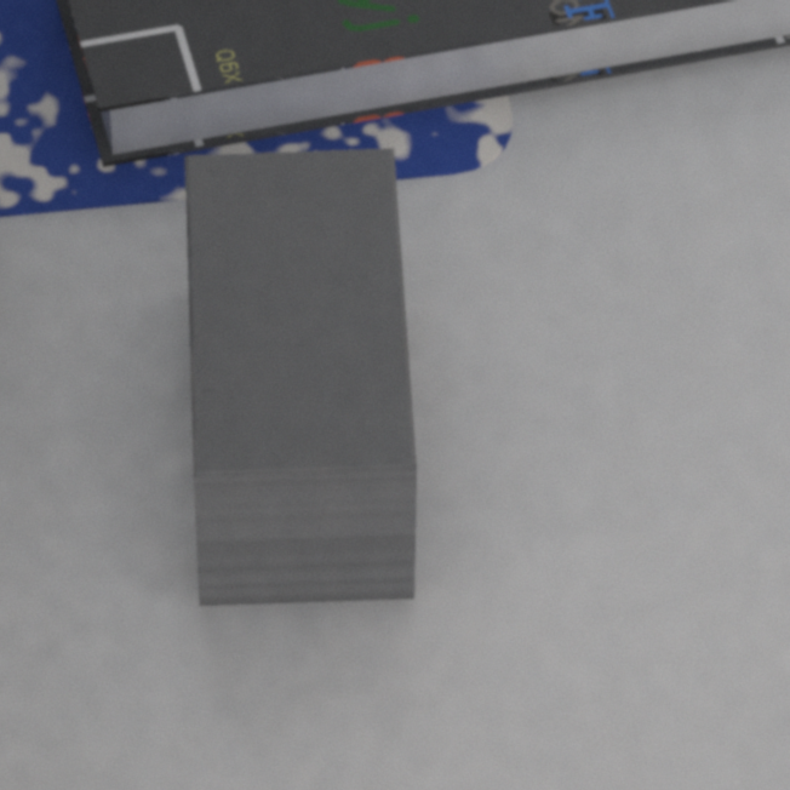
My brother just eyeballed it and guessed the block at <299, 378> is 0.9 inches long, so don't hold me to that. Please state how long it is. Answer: 2.8 inches
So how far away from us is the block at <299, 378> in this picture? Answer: 24.4 inches
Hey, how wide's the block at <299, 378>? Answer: 1.2 inches
